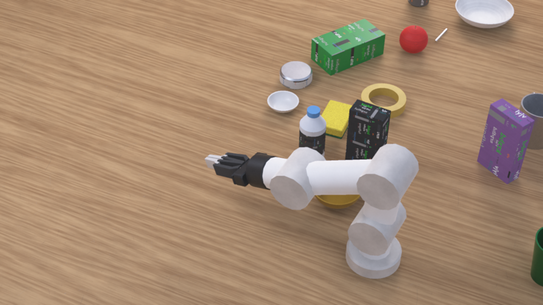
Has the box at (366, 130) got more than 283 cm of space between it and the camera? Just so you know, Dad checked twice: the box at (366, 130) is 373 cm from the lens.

yes

